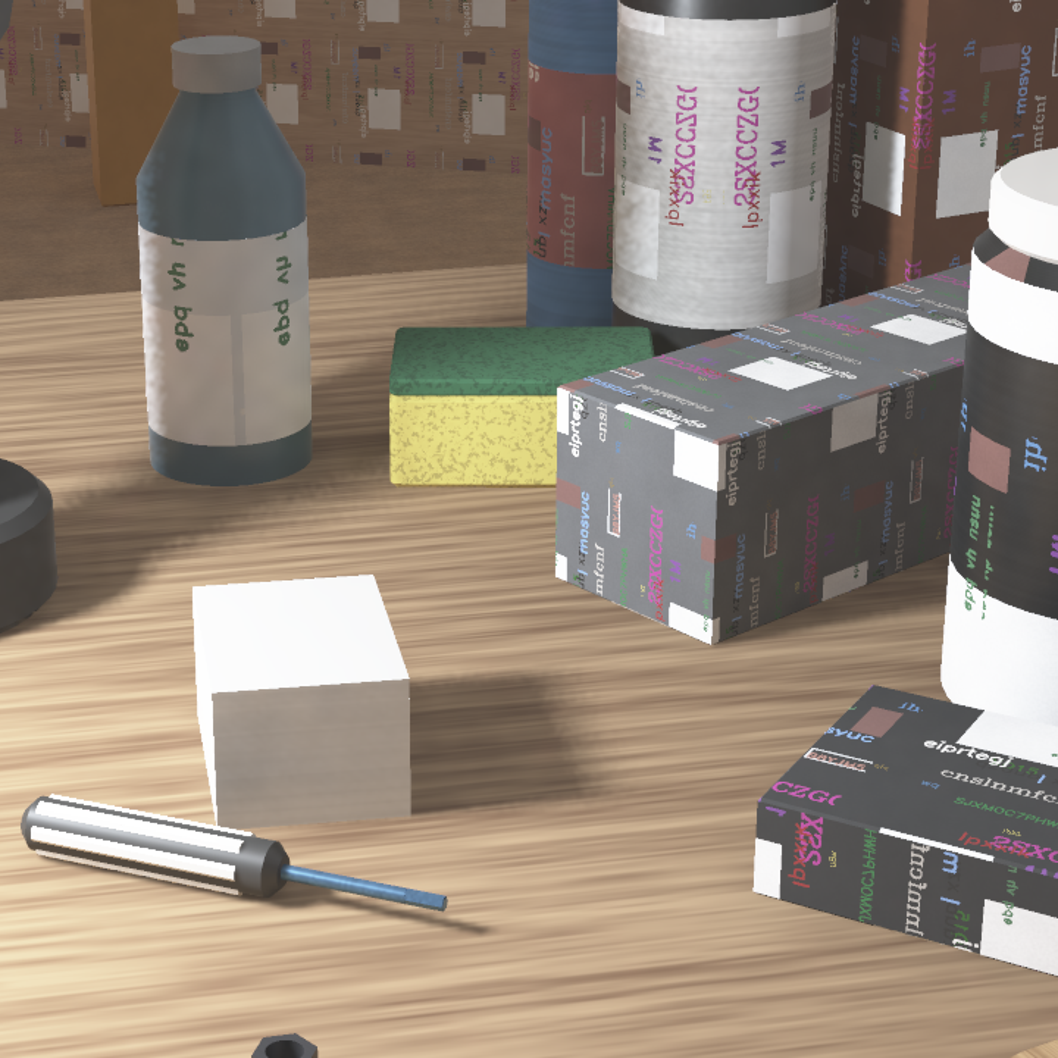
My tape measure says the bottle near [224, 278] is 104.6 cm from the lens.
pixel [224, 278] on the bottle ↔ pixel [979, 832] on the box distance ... 42.5 cm
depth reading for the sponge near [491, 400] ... 105.6 cm
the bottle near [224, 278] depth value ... 104.6 cm
